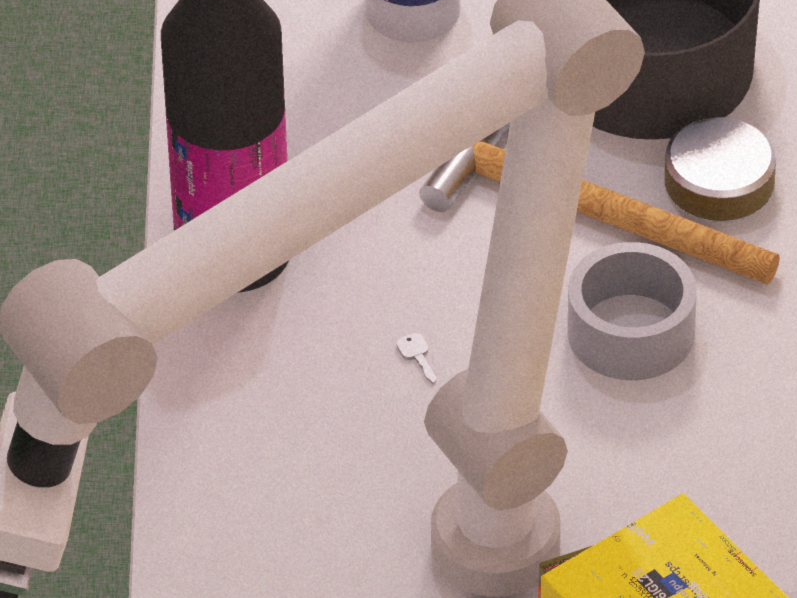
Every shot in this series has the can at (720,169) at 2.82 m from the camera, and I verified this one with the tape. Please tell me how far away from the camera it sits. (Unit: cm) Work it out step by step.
Distance from the camera = 282.0 cm (from the question)
So the depth is 282.0 cm.
